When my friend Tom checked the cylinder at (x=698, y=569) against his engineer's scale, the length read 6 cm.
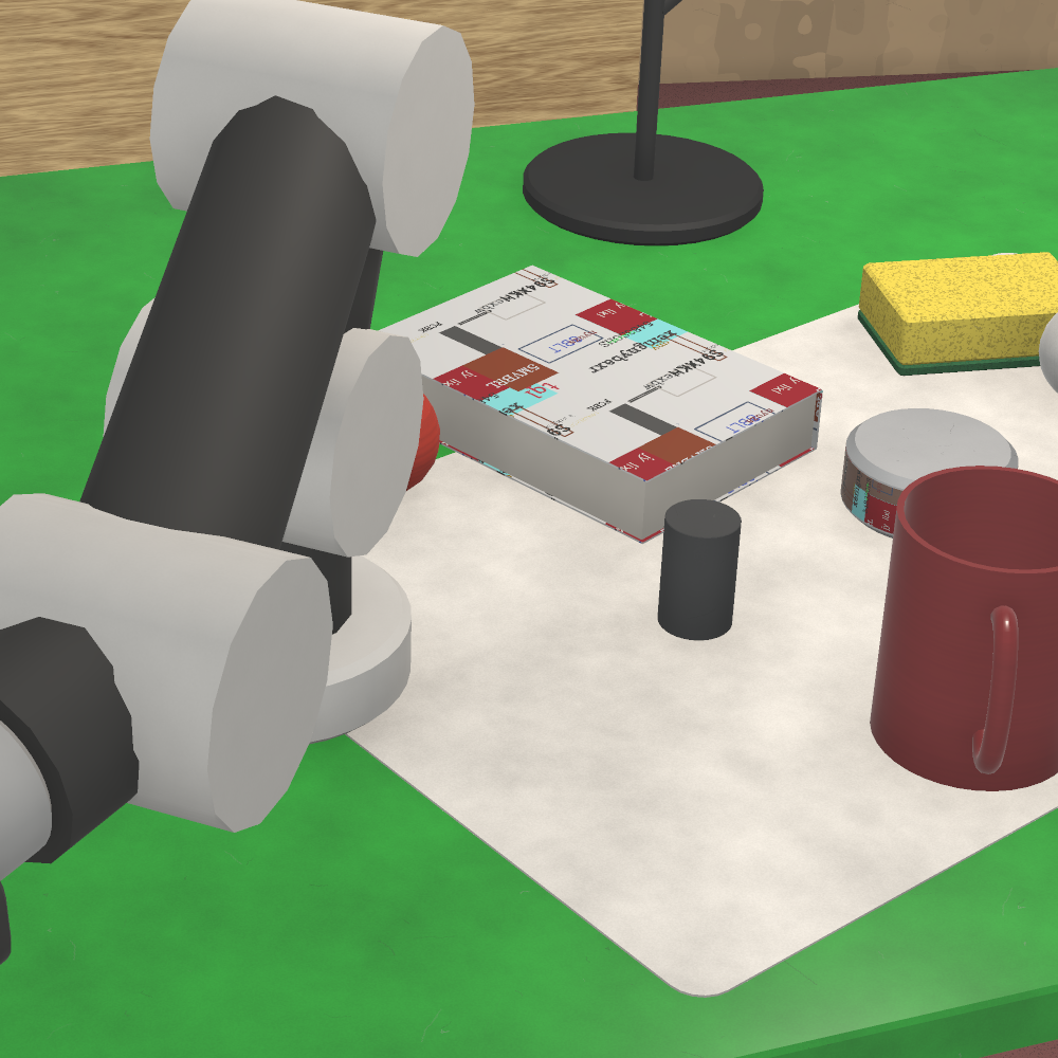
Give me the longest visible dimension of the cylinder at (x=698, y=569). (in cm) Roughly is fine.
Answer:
6 cm
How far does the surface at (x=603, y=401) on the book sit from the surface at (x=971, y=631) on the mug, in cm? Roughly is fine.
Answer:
29 cm
